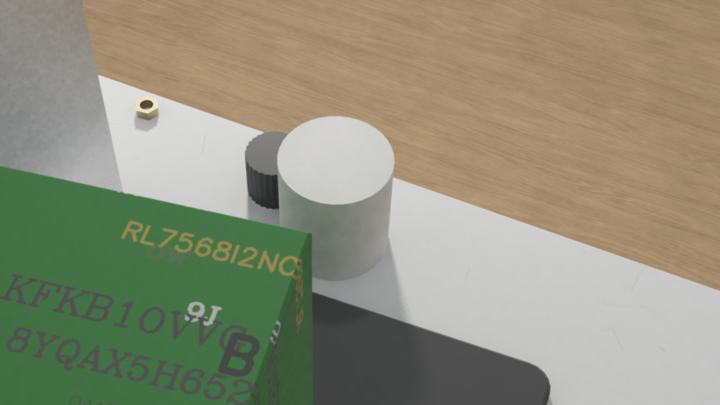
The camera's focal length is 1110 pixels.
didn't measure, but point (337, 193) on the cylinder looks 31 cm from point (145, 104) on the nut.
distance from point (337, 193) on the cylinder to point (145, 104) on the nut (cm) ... 14
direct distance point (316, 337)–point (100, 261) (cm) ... 18
